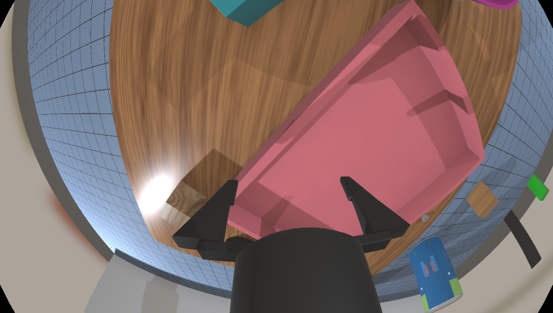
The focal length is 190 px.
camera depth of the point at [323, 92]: 10.9 centimetres.
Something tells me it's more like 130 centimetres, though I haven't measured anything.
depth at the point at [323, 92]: 10.9 centimetres.
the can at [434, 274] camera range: 16.8 centimetres.
